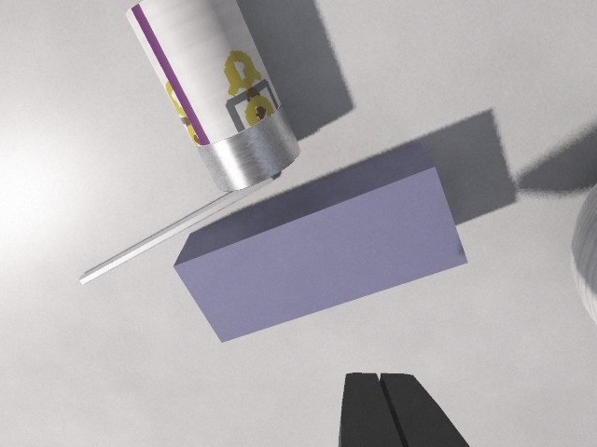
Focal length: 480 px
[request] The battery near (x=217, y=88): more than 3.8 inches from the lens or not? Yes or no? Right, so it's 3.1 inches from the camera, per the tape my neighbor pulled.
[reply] no
